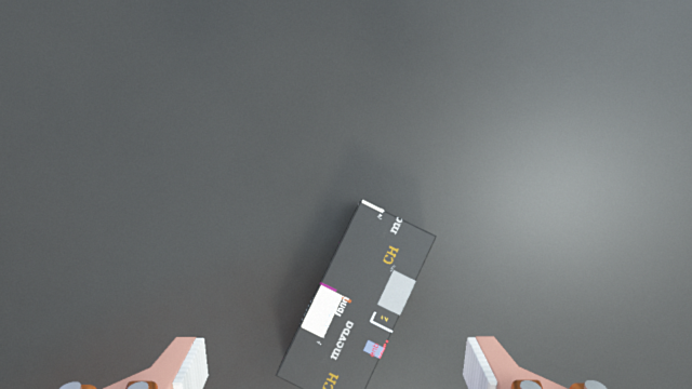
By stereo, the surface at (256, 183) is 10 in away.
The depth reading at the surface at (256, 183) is 10 in.
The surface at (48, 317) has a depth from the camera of 10 in.
